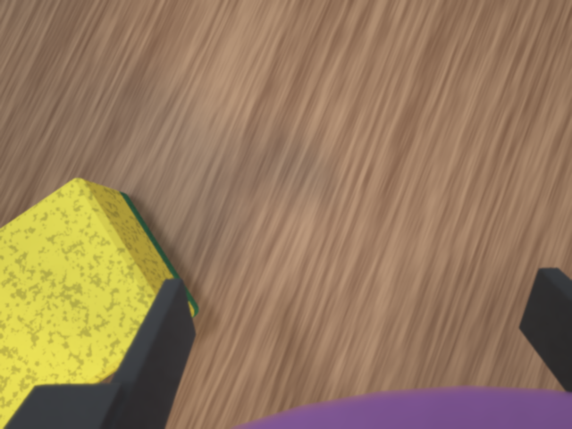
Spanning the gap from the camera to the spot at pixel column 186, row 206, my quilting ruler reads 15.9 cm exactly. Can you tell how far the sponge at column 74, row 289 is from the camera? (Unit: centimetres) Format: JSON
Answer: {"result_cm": 12.2}
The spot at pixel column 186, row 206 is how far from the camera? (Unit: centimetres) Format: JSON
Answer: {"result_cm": 15.9}
